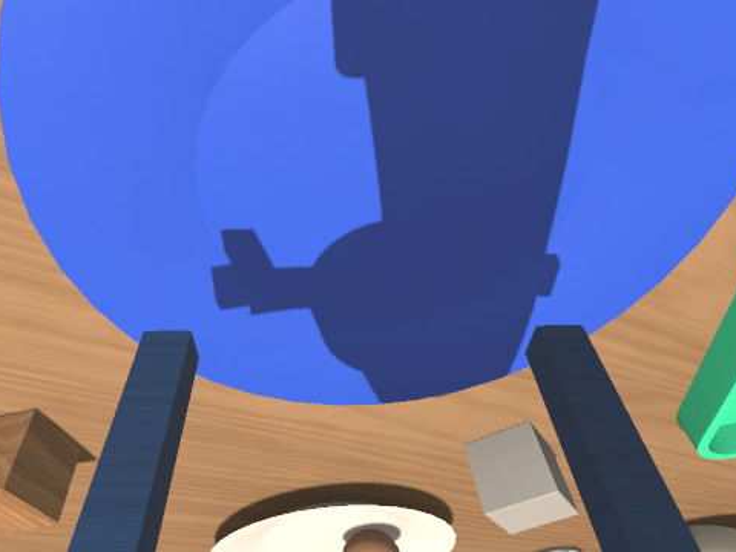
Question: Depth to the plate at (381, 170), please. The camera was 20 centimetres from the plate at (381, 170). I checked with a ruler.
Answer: Depth: 20 centimetres.

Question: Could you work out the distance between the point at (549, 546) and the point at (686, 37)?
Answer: Straight line: 57 centimetres.

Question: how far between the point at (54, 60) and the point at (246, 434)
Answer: 26 centimetres

